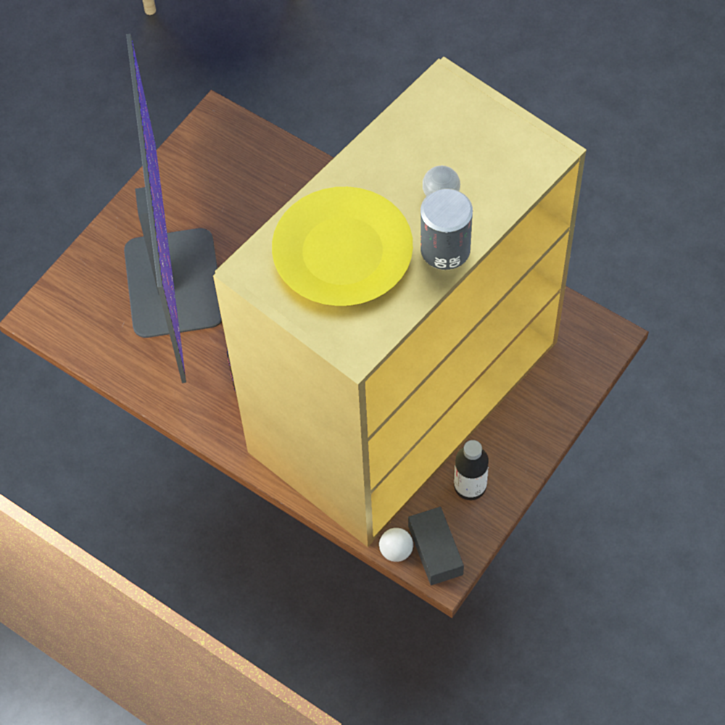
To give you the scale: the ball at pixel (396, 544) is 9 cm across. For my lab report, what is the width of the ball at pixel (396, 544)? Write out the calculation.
True size = 9.0 cm (as stated)
No estimate is needed, so the answer is 9.0 cm.
